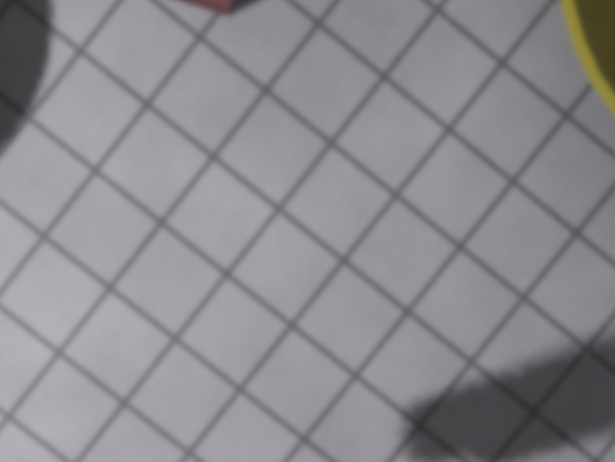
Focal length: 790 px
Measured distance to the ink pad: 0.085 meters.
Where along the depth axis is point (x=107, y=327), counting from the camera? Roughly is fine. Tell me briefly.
I'd say 0.21 meters.

